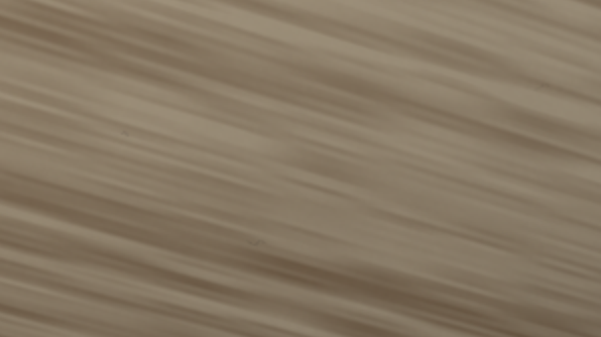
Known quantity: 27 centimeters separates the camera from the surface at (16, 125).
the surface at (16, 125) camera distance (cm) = 27
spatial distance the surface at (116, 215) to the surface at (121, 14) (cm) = 7.5
